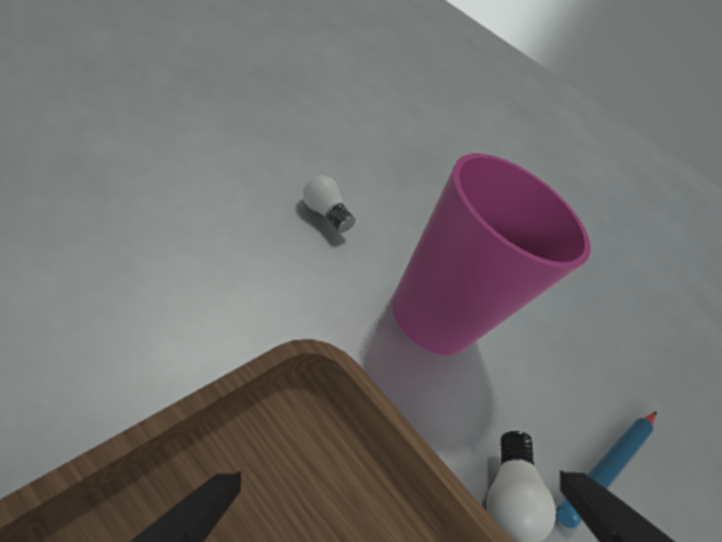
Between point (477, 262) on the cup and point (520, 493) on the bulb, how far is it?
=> 3.5 in.
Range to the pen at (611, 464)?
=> 9 in.
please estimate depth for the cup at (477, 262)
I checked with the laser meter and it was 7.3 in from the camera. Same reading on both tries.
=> 7.3 in.
